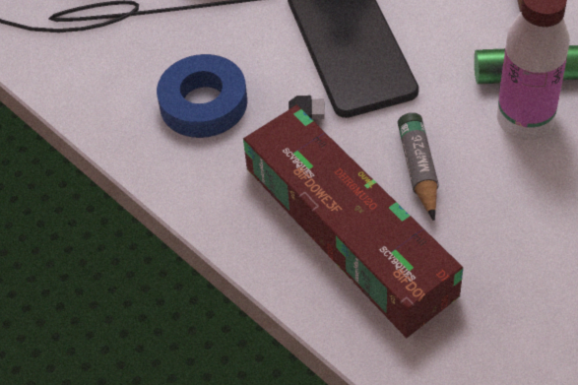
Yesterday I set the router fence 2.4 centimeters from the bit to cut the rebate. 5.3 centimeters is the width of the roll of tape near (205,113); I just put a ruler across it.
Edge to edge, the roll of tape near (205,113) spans 5.3 centimeters.
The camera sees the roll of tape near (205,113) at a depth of 68.3 centimeters.
